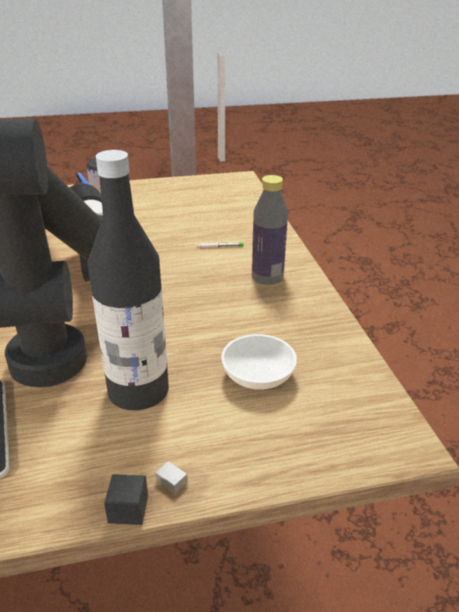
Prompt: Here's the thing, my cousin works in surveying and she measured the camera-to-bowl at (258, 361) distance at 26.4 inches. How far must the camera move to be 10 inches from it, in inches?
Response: Going by the figure you gave, it's 16.4 inches.

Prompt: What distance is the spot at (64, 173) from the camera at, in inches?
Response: The camera is 133.8 inches from the spot at (64, 173).

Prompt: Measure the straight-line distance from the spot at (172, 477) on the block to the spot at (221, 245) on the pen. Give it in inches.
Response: Straight line: 18.2 inches.

